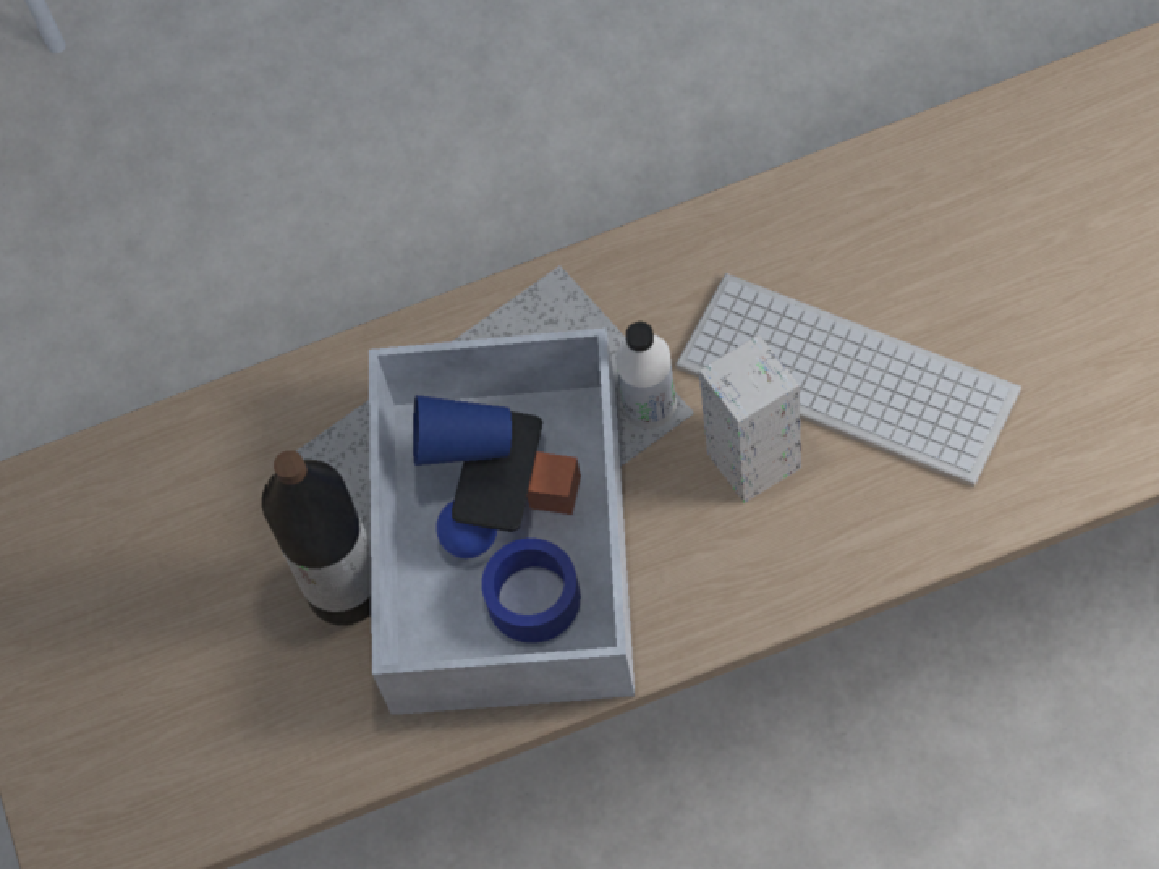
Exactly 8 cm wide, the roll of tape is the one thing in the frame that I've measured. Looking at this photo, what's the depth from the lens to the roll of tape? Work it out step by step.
Actual size = 8.0 cm (your figure)
Edge pixels: (488, 605), (575, 575)
Size in the image = sqrt((575 - 488)**2 + (605 - 575)**2) = 92 px
Focal length ~ 2380 px
Depth = focal length * actual size / size in the image = 2380 * 8.0 / 92 = 207.0 cm
